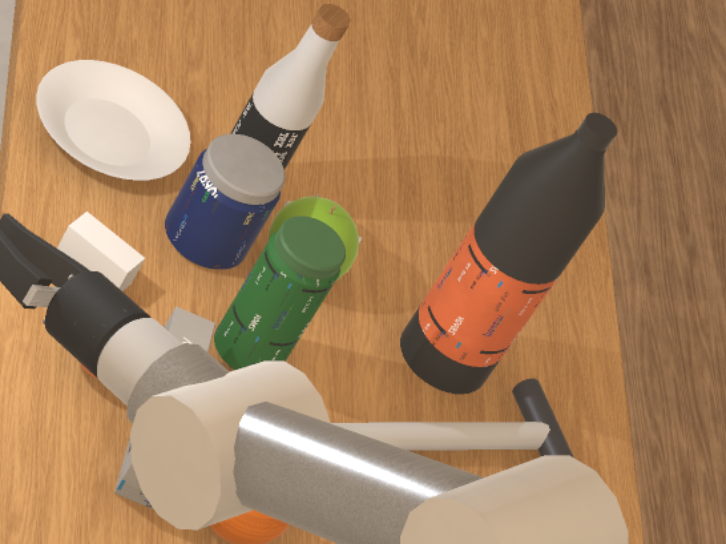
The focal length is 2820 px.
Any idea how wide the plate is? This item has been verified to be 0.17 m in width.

0.17 m.

